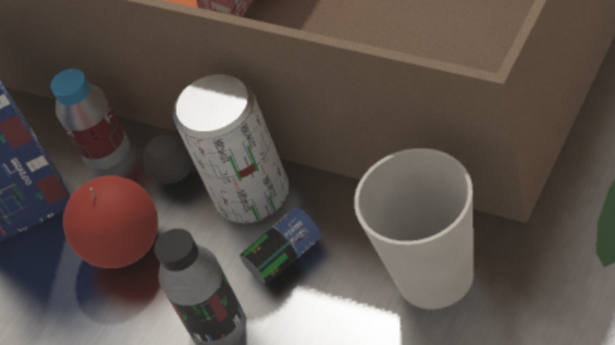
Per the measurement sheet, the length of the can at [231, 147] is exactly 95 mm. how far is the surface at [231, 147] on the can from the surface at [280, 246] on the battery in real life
65 mm
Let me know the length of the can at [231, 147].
95 mm
